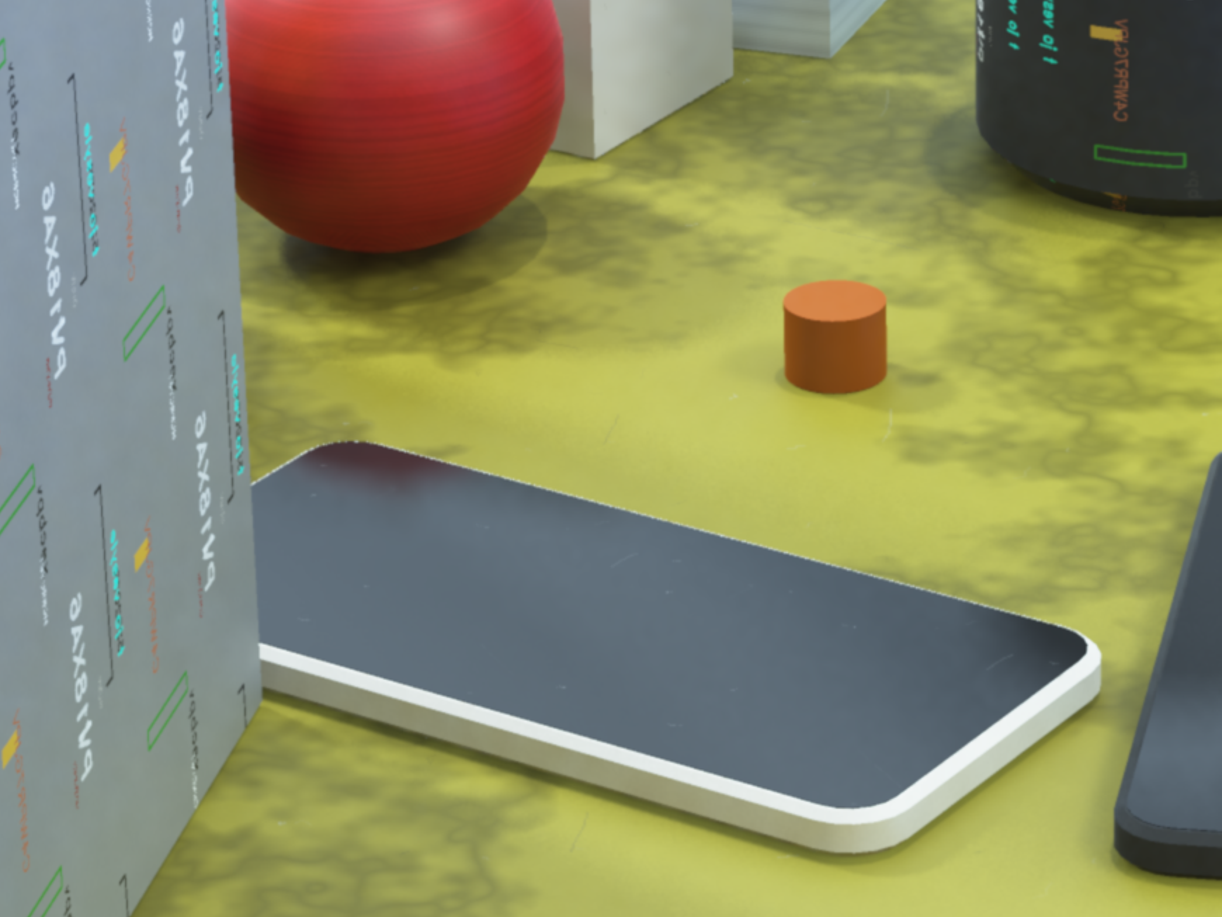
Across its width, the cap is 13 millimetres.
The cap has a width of 13 millimetres.
